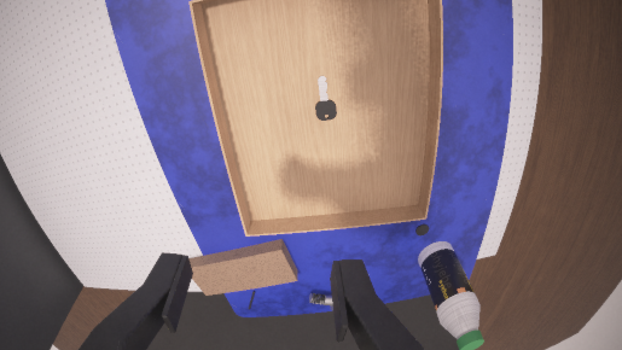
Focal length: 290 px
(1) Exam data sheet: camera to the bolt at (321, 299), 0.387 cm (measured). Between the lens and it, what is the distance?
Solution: It looks closer to 0.387 m, so I'd double-check that 0.387 cm.
